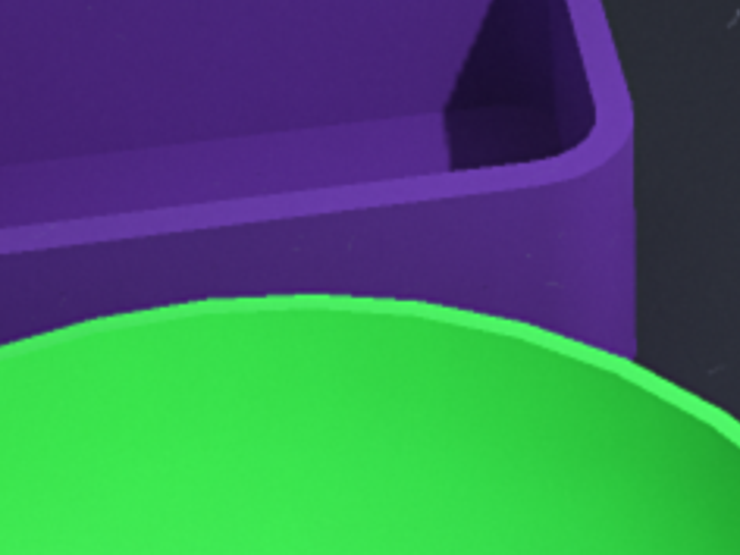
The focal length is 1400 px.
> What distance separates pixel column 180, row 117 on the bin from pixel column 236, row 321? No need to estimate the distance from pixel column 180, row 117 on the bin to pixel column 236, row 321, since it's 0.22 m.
0.22 m.
